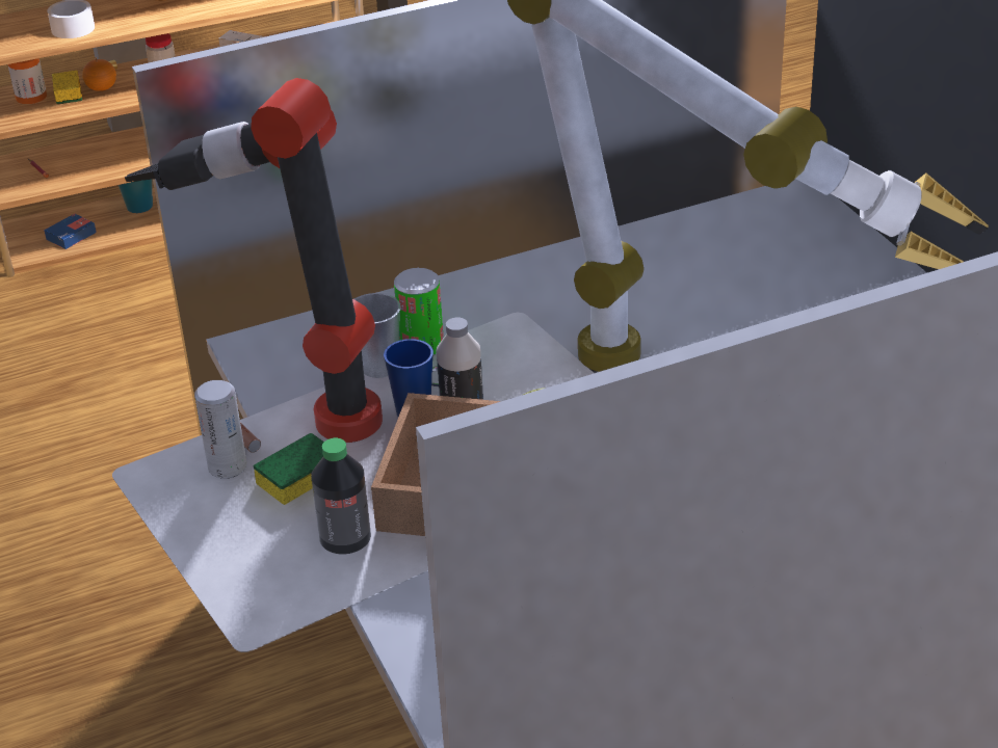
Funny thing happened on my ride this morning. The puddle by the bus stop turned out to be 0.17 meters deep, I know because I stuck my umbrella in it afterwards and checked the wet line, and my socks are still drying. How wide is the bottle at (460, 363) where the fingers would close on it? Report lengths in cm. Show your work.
Depth ≈ 239.9 cm
Opposite edges: (436, 360), (480, 358)
Size in the image = √((480 - 436)² + (360 - 358)²) = 44 px
Focal length ≈ 1750 px
True size = depth · size in the image / focal length = 239.9 · 44 / 1750 = 6.0 cm
